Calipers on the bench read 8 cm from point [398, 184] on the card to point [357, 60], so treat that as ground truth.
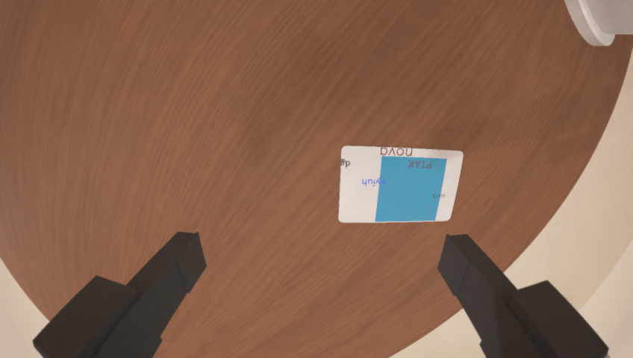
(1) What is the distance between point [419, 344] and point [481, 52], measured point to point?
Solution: 218 cm
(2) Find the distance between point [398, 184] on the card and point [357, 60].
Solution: 8 cm
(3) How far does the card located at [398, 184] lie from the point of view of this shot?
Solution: 15 cm from the camera.
